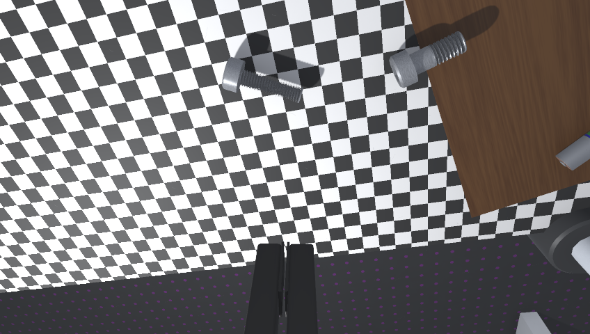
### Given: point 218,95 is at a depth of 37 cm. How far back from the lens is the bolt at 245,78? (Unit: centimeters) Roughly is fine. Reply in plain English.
The camera is 34 cm from the bolt at 245,78.

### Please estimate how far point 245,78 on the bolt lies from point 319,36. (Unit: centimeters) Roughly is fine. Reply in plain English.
It comes to 9 cm.

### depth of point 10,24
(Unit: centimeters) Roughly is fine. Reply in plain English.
That's 34 cm.

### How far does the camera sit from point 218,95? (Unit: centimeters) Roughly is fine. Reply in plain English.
Depth: 37 cm.

